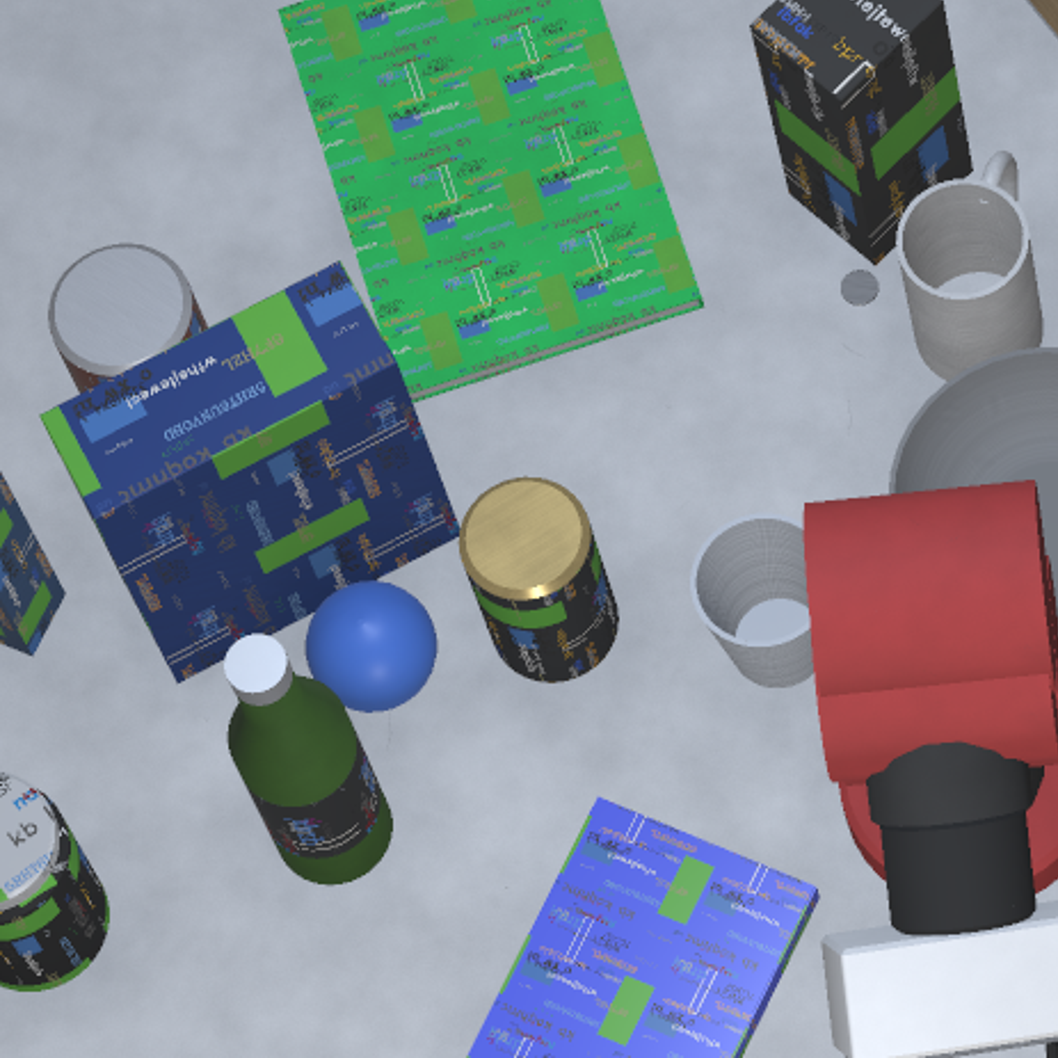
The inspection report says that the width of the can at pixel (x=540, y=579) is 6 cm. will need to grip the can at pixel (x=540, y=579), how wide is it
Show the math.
Real span = 6.0 cm (your figure)
No estimate is needed, so the answer is 6.0 cm.
